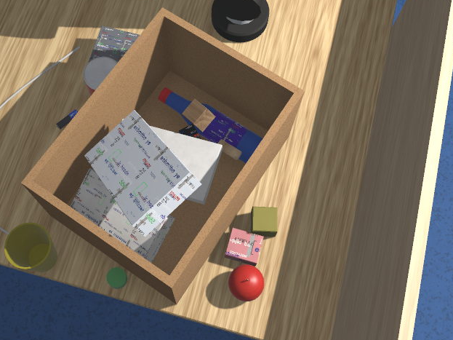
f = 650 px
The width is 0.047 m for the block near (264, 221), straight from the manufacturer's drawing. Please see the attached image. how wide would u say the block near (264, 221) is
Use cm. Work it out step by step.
Physical size ≈ 4.7 cm (as stated)
No estimate is needed, so the answer is 4.7 cm.
